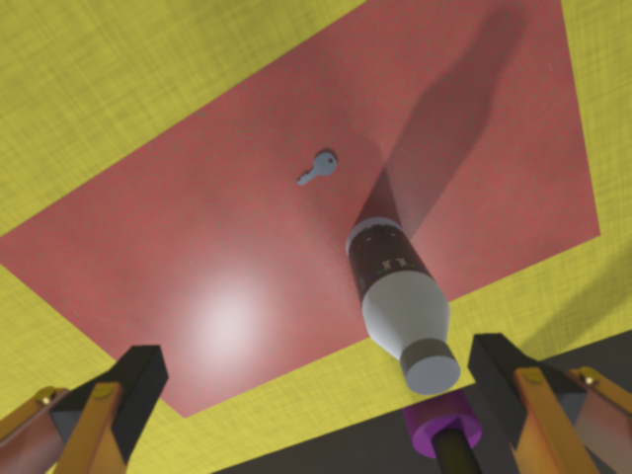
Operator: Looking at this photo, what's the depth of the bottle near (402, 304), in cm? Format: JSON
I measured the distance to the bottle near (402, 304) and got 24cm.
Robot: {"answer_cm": 24}
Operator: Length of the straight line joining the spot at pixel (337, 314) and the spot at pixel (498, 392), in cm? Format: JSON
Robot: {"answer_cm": 31.2}
